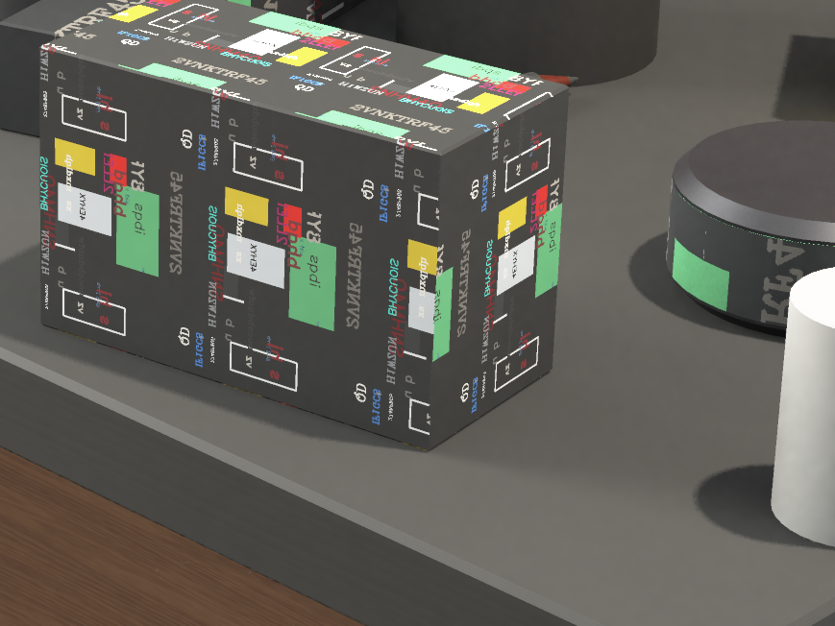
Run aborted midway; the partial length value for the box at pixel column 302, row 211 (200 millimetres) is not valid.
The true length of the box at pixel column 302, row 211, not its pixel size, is 140 millimetres.
